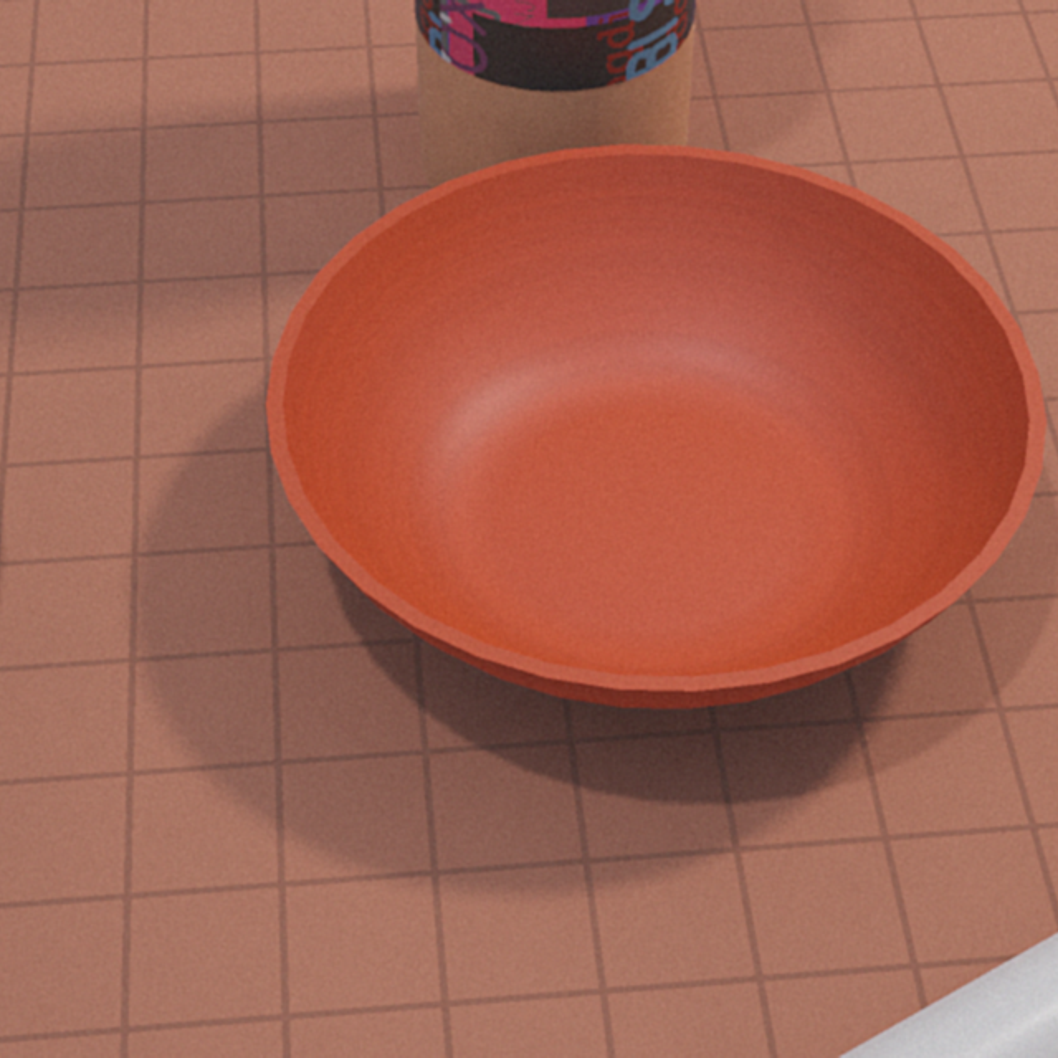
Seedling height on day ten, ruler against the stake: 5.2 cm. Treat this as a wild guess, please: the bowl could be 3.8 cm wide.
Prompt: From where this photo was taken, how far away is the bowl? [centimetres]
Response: Roughly 49.8 cm.

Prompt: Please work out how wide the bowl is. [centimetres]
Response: Roughly 14 cm.

